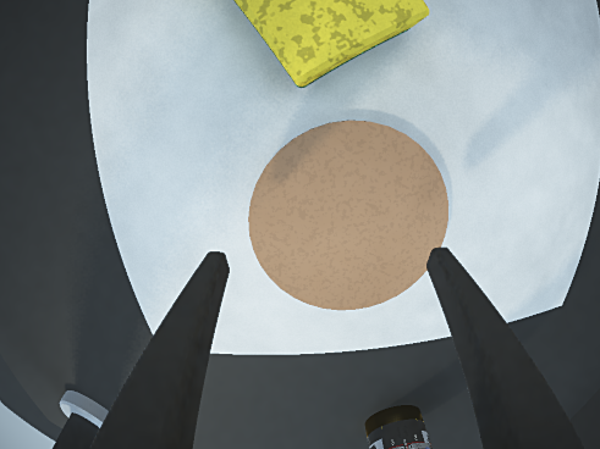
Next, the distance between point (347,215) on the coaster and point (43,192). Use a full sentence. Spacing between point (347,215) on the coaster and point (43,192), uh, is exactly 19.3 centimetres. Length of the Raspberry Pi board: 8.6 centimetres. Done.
Measured point to point, point (347,215) on the coaster and point (43,192) are 19.3 centimetres apart.

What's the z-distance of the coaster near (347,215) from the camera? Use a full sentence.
The coaster near (347,215) is at a depth of 13 centimetres.

